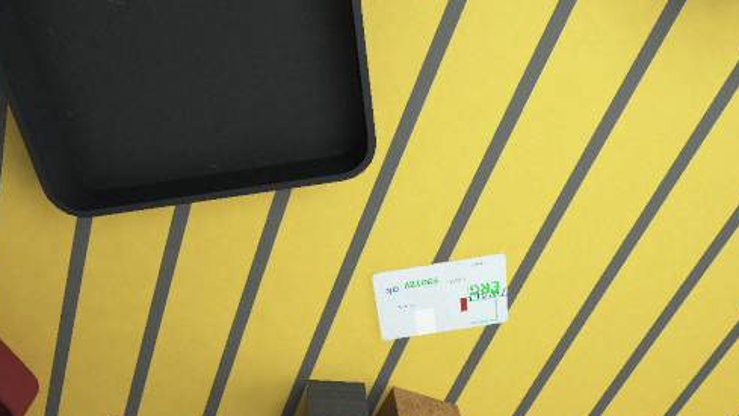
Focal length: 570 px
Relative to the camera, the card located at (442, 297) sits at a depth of 15 in.
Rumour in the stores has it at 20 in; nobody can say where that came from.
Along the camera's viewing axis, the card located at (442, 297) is 15 in out.
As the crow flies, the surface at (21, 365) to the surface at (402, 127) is 12 in.
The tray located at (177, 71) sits 12 in from the camera.
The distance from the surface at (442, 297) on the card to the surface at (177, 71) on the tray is 8 in.
